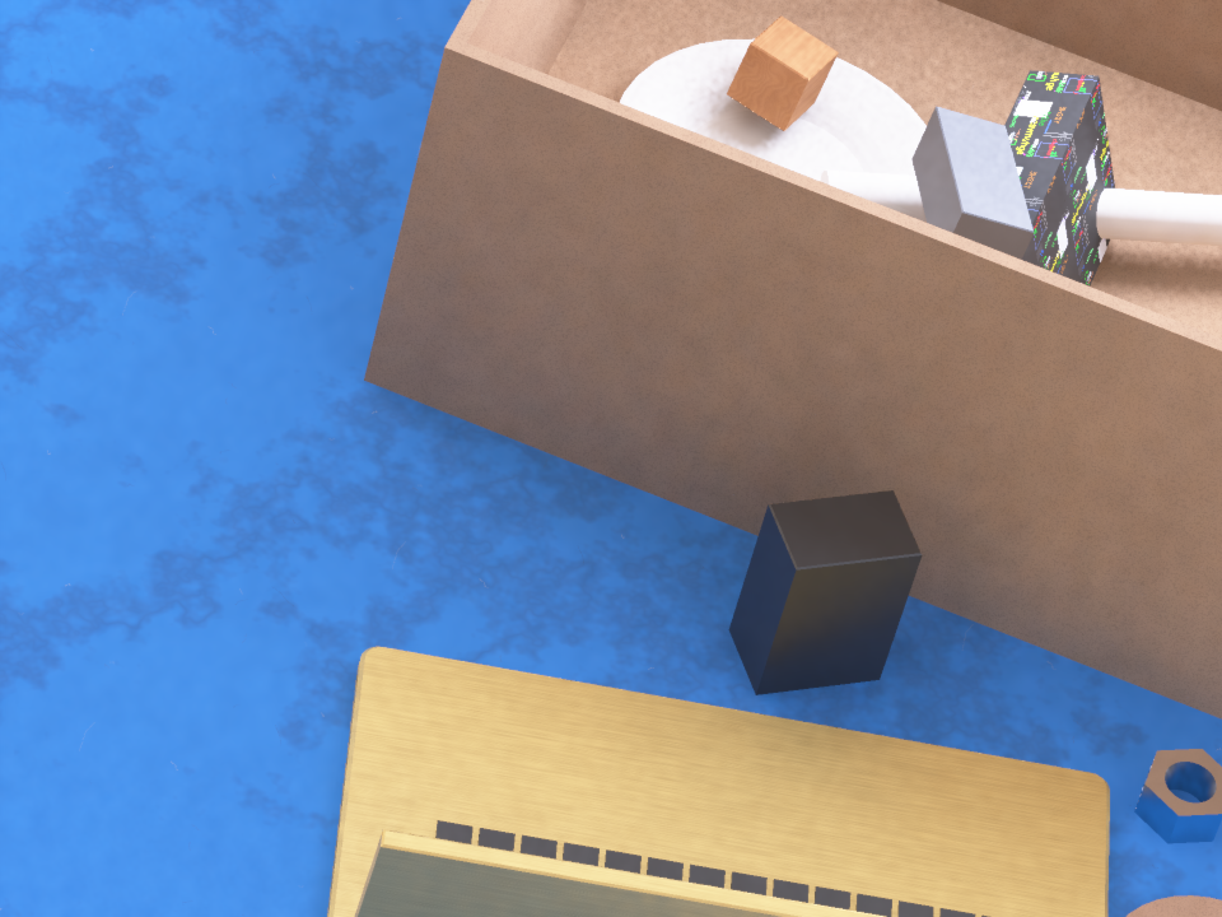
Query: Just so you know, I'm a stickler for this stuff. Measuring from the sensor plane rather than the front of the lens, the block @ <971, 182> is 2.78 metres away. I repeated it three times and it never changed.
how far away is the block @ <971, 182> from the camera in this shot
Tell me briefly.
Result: Depth: 2.78 metres.
